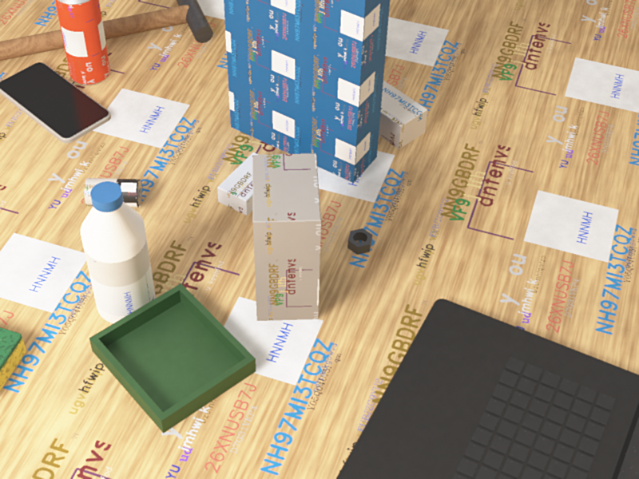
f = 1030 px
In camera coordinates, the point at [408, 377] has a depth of 1041 mm.
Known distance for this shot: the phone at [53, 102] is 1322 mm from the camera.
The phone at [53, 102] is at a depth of 1322 mm.
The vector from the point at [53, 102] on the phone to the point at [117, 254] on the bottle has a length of 390 mm.
